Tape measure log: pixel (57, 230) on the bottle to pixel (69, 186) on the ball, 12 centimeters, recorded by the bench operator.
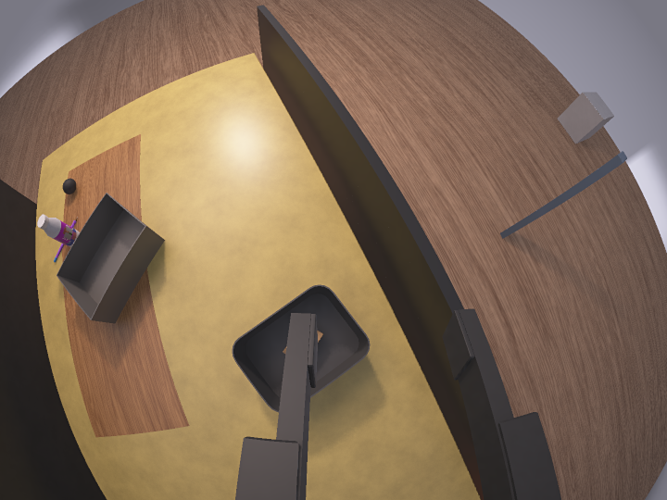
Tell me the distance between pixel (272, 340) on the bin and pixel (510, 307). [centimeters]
107.5

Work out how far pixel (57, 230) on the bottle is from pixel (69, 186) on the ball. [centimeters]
12

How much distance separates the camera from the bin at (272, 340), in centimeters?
35.1

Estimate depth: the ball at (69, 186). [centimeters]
36.2

